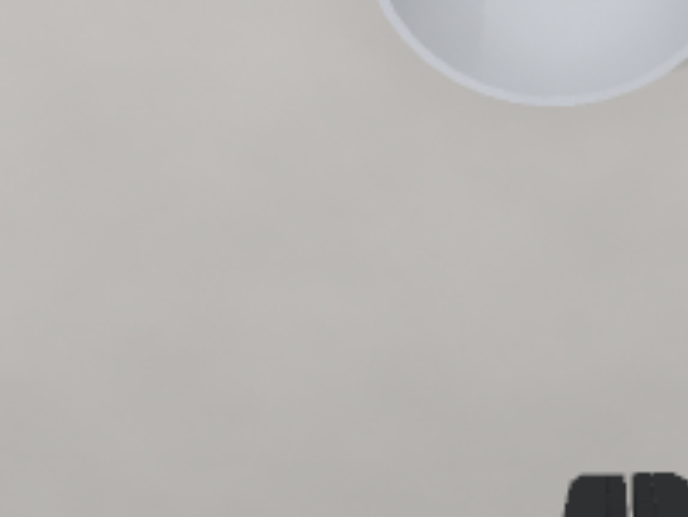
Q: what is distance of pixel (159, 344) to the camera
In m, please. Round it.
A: About 0.46 meters
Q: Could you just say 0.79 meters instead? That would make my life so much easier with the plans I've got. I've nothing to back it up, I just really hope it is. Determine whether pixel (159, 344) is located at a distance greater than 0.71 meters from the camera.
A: No
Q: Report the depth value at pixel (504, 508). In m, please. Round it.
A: About 0.5 meters
